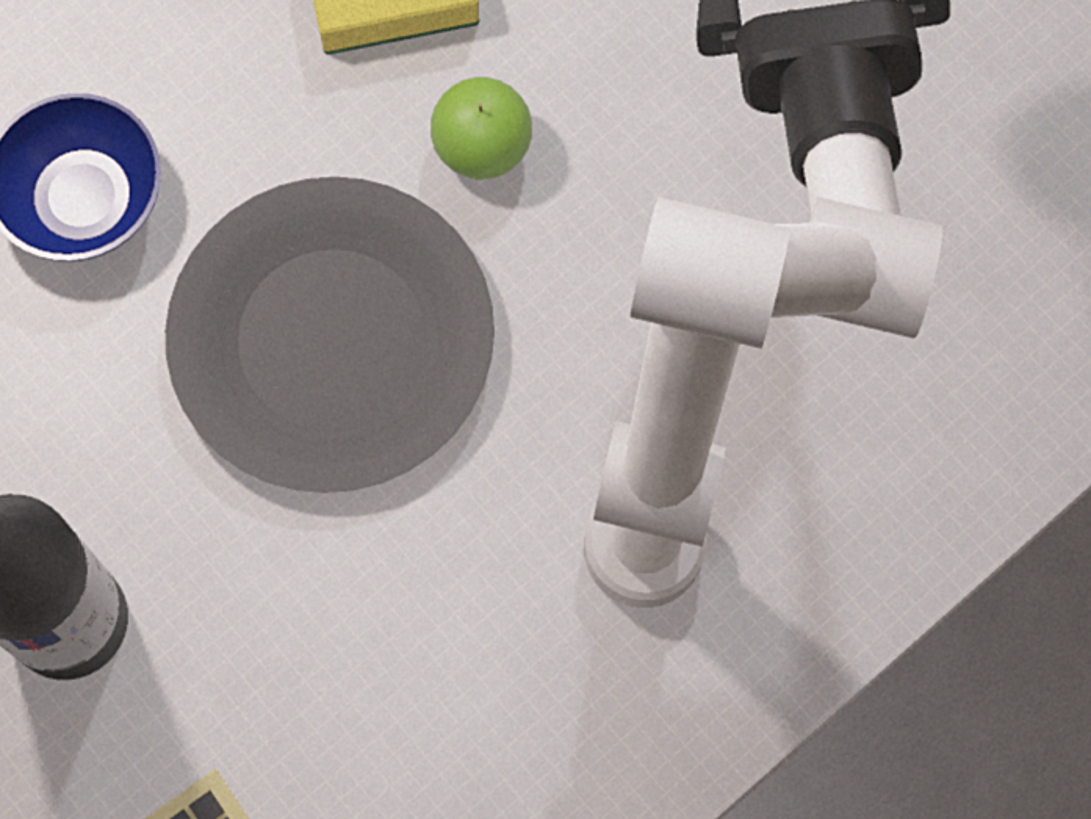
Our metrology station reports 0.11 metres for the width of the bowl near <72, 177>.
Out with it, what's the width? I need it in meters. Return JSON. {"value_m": 0.11}
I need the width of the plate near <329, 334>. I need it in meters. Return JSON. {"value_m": 0.2}
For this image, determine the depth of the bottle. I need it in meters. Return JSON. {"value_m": 1.24}
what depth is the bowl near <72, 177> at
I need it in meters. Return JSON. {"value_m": 1.53}
